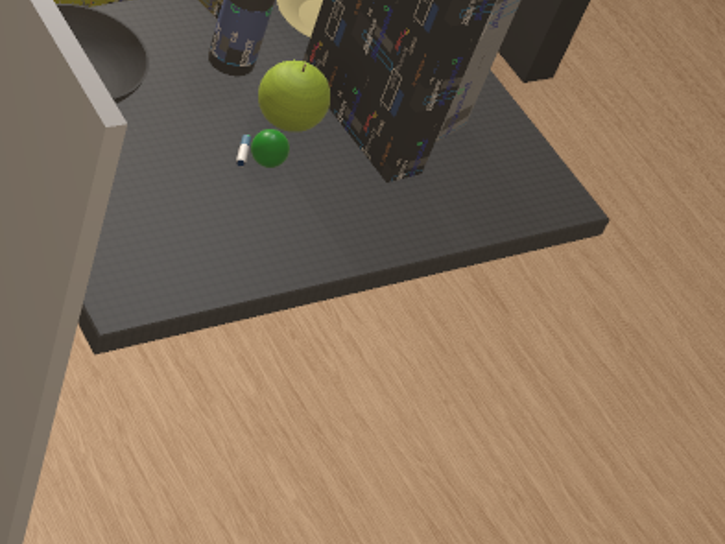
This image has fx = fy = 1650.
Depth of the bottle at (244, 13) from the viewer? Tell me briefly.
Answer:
Estimated at 1.85 m.
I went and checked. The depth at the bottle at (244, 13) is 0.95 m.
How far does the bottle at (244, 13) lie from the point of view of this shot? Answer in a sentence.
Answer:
That's given as 0.95 m.
